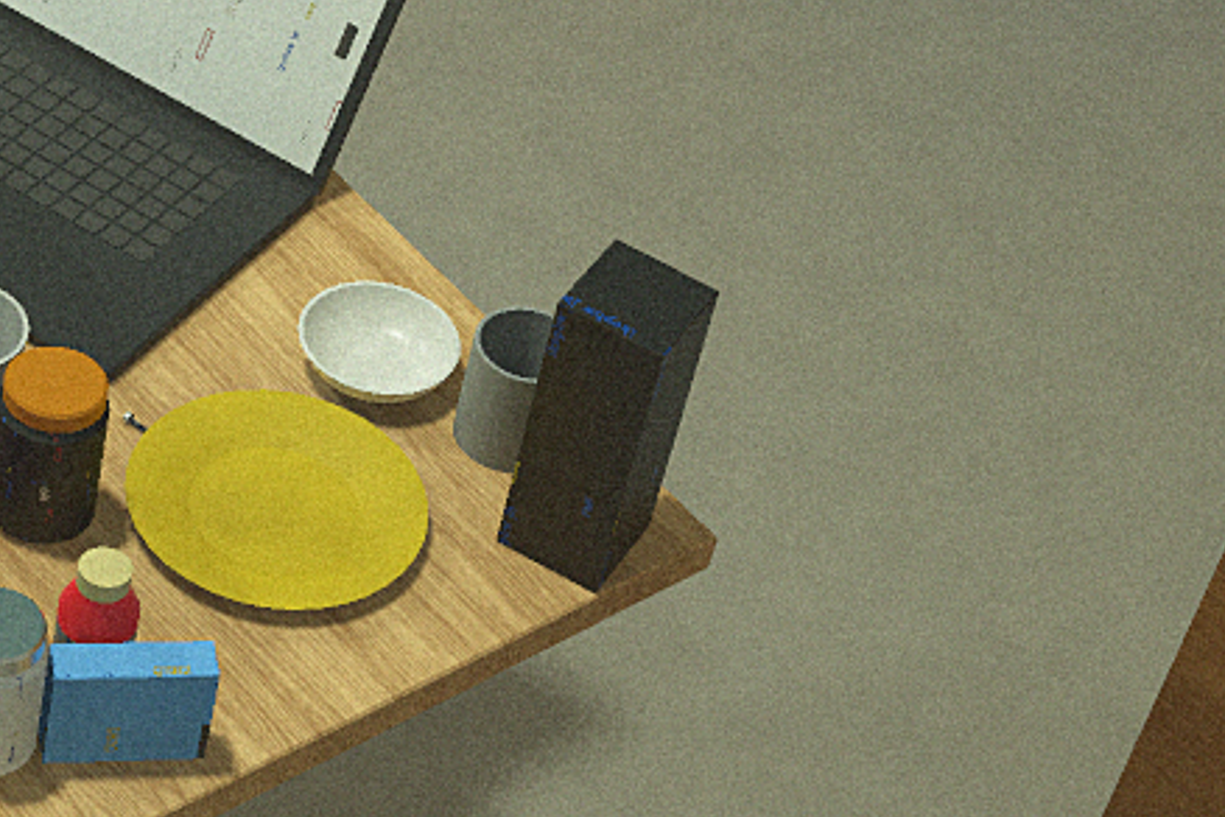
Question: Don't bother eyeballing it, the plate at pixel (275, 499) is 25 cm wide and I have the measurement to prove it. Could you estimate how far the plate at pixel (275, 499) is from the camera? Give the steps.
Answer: Physical span = 25.0 cm (as stated)
Endpoints: (127, 499), (426, 499)
Span in the image = 426 - 127 = 299 px
Focal length ≈ 3700 px
Distance from the camera = focal length · physical span / span in the image = 3700 · 25.0 / 299 = 309.4 cm
